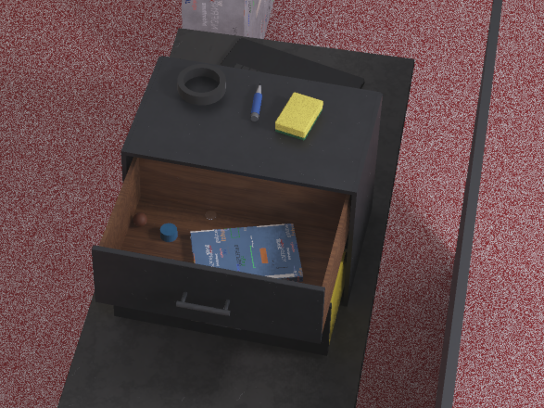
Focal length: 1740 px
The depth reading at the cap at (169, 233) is 11.6 ft.
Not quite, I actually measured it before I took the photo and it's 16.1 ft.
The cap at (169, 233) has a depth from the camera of 16.1 ft.
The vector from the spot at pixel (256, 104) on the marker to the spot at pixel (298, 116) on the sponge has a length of 0.4 ft.
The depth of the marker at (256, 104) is 16.2 ft.
